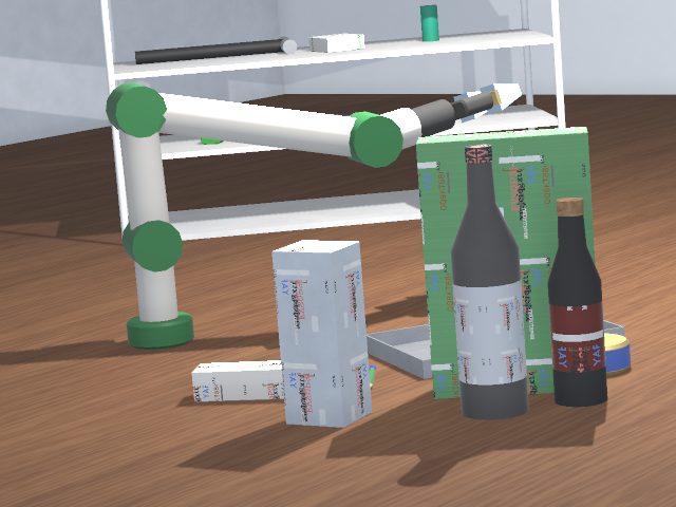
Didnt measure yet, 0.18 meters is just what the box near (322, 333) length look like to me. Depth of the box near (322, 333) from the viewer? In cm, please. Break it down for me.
Physical size: about 20.8 cm
Endpoints: (315, 241), (329, 426)
Size in pixels = sqrt((329 - 315)^2 + (426 - 241)^2) = 186 px
Focal length: about 2000 px
Distance from the camera = focal length * physical size / size in pixels = 2000 * 20.8 / 186 = 223.7 cm
